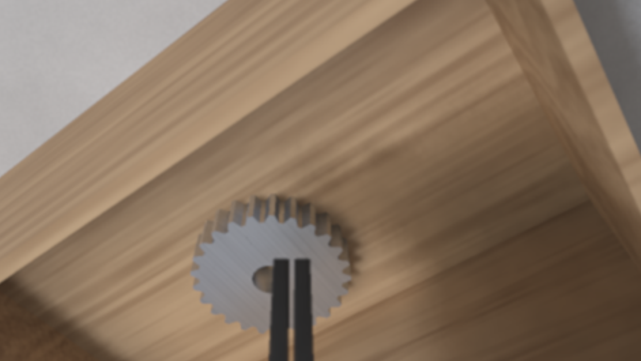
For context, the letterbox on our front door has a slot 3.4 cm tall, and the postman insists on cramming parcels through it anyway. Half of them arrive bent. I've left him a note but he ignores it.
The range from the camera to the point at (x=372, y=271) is 18 cm.
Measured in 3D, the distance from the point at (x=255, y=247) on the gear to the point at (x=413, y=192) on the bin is 5 cm.
